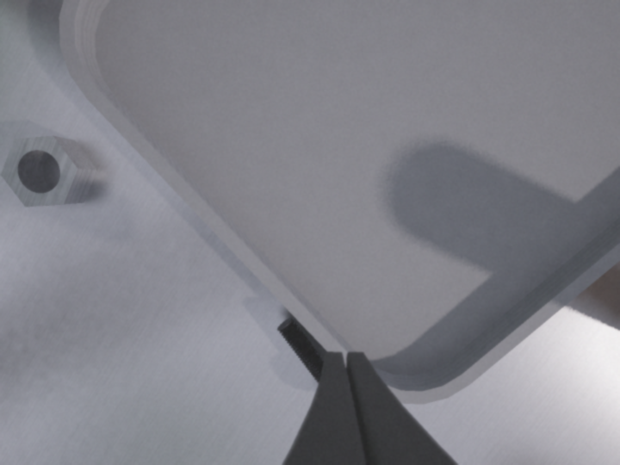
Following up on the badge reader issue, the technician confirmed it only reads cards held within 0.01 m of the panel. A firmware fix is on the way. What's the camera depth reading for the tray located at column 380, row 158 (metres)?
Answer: about 0.15 m
